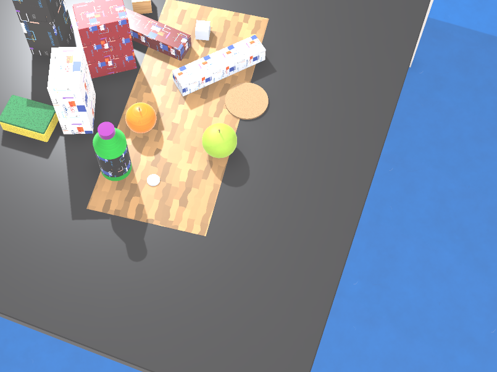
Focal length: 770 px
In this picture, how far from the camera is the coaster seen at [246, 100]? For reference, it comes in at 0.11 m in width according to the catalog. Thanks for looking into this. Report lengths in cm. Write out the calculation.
Physical size = 11.0 cm (given)
Edges: (225, 101), (268, 101)
Apparent size = 268 - 225 = 43 px
Depth = focal length * physical size / apparent size = 770 * 11.0 / 43 = 197.0 cm
